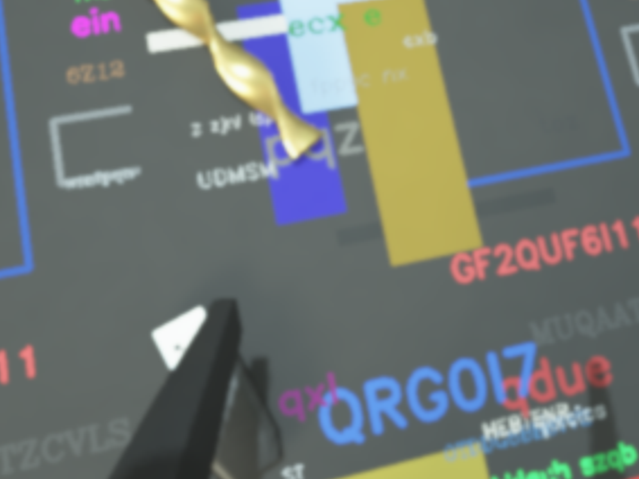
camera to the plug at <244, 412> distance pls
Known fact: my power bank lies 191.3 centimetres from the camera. The camera is 19.6 centimetres from the plug at <244, 412>.
